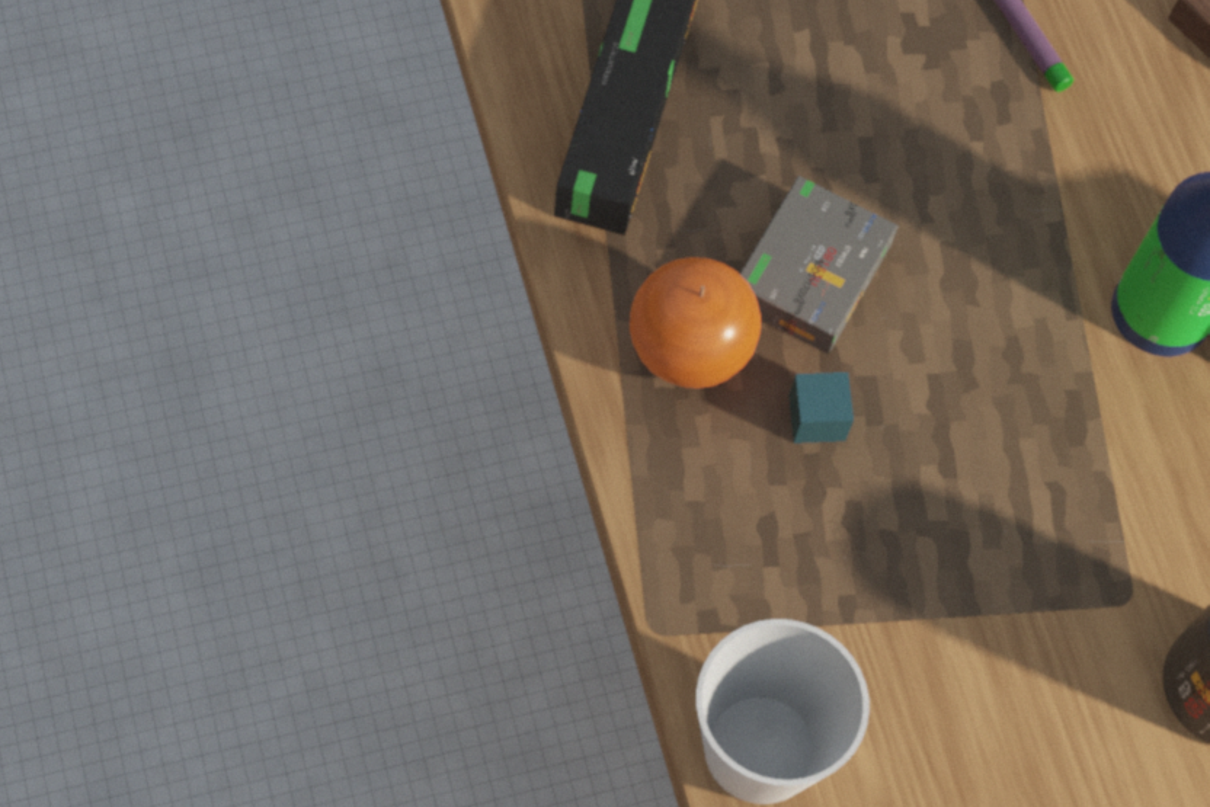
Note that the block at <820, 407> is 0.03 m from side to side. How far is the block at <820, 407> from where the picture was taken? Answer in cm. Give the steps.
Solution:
True span ≈ 3.0 cm (from the question)
Opposite edges: (790, 409), (851, 406)
Span in pixels = √((851 − 790)² + (409 − 406)²) = 61 px
Focal length ≈ 2310 px
Distance = focal length × true span / span in pixels = 2310 × 3.0 / 61 = 113.6 cm
